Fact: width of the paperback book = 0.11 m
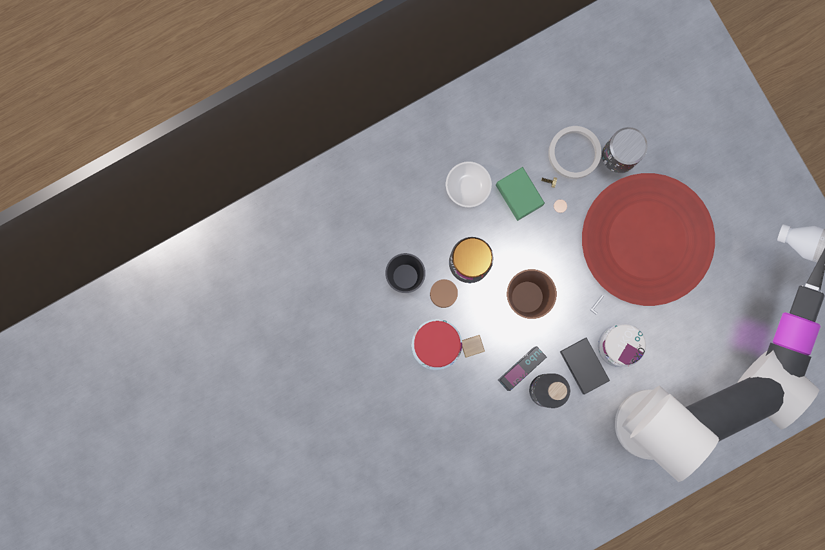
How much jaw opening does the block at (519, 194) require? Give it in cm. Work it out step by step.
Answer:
Depth ~ 287.4 cm
Edges: (506, 202), (534, 185)
Span in pixels = sqrt((534 - 506)**2 + (202 - 185)**2) = 33 px
Focal length ~ 1610 px
Real span = depth * span in pixels / focal length = 287.4 * 33 / 1610 = 5.9 cm
